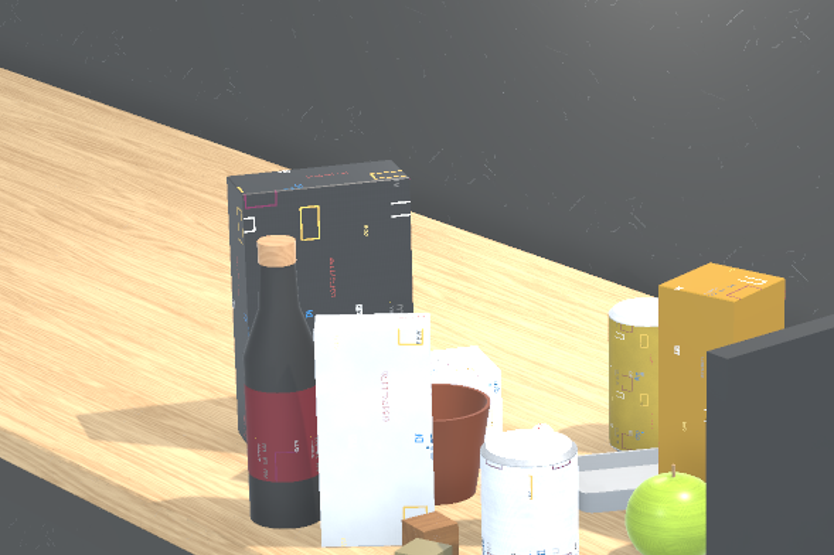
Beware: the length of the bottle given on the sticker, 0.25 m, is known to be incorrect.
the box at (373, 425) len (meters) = 0.19
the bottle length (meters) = 0.24
